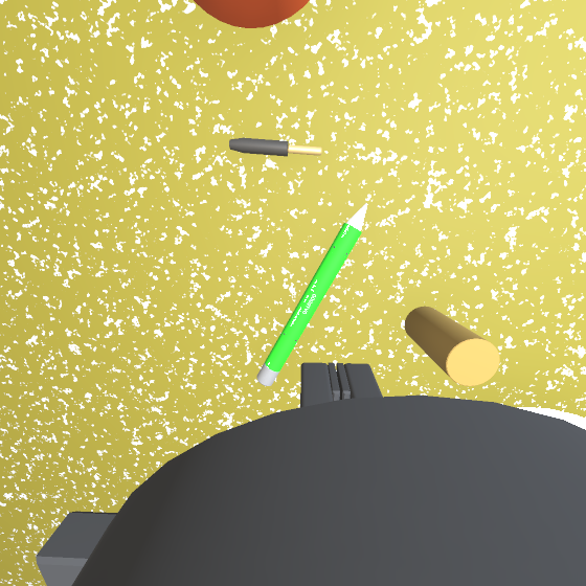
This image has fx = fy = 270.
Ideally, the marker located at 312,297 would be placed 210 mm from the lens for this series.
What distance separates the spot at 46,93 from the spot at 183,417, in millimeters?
206 mm
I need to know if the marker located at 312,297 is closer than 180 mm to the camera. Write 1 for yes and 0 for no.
1
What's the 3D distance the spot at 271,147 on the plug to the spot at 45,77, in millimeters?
127 mm
